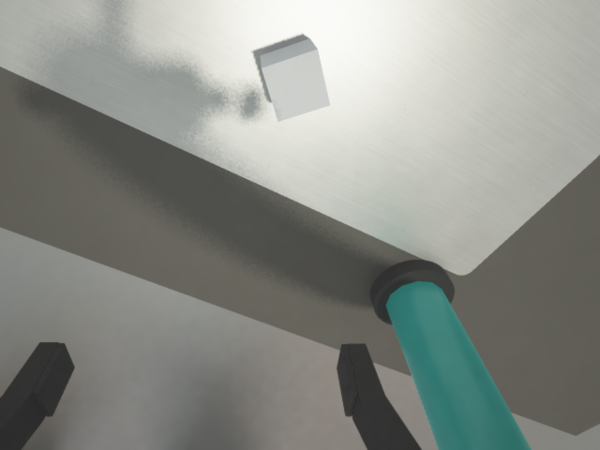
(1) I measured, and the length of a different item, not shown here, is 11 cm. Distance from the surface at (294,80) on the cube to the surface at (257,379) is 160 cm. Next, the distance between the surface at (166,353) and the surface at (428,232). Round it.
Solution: 139 cm
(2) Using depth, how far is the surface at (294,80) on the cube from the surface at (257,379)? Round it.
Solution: 160 cm
